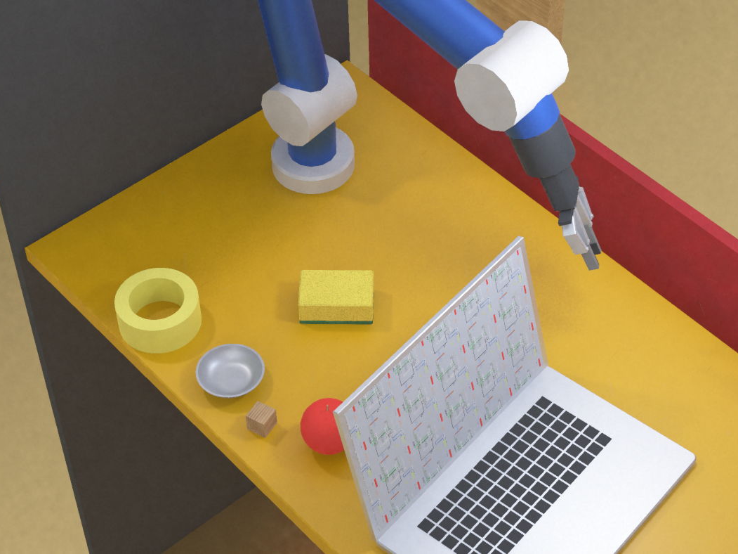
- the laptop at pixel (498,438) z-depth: 2.21 metres
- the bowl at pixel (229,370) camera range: 2.31 metres
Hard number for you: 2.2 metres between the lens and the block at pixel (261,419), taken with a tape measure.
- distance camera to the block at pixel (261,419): 2.2 metres
